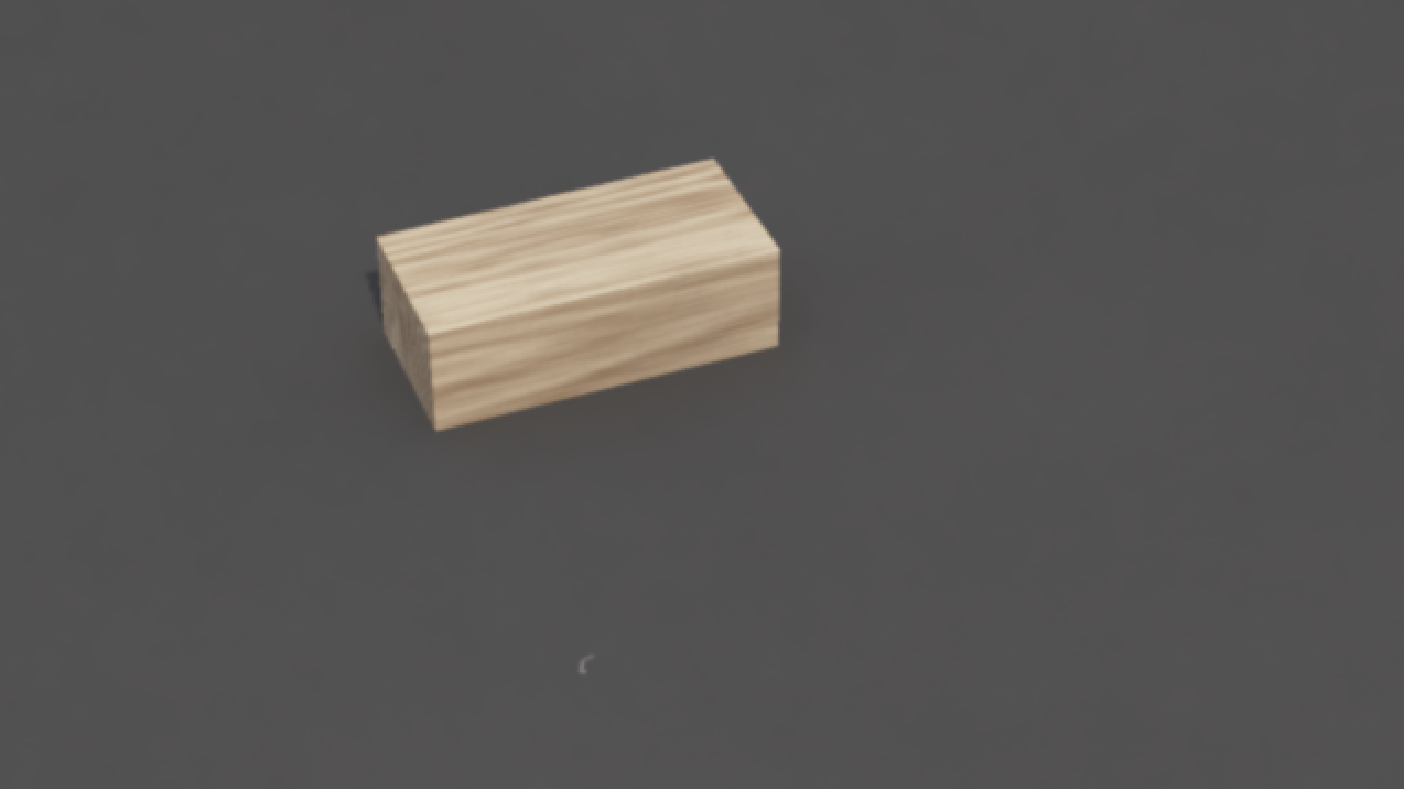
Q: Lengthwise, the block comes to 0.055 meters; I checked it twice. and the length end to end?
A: 0.055 meters
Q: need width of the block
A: around 0.029 meters
